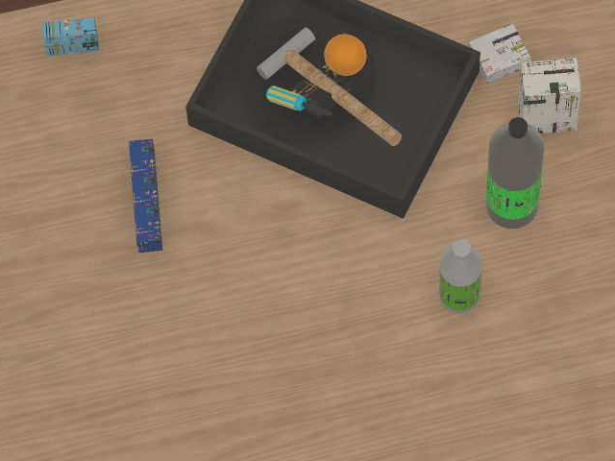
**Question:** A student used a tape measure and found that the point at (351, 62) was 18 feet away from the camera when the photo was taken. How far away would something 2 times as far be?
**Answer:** 36 feet

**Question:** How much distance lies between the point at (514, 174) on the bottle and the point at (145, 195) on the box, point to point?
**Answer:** Roughly 2 feet

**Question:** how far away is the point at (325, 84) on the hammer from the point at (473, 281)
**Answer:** Roughly 1.5 feet

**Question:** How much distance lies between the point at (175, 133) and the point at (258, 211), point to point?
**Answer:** Roughly 0.6 feet

